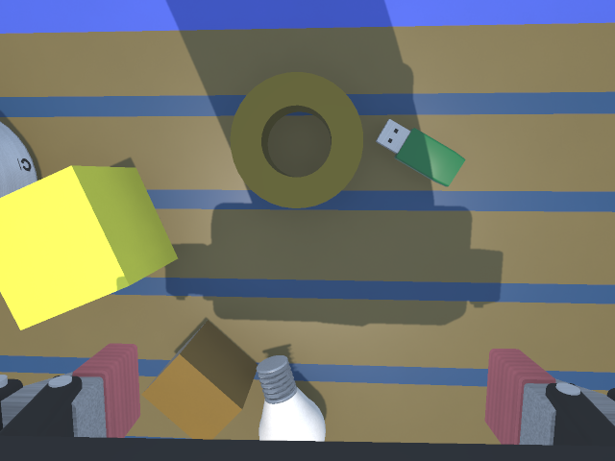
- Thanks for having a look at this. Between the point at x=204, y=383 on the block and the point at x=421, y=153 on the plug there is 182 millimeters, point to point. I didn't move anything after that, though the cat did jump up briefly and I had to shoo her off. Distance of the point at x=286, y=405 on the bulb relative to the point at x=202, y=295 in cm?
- Approximately 8.9 centimetres.
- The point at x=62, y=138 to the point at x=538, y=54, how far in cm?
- Approximately 29.9 centimetres.
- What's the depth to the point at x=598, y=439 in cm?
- Approximately 8.8 centimetres.
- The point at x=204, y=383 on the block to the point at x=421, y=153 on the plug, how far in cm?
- 18.2 centimetres.
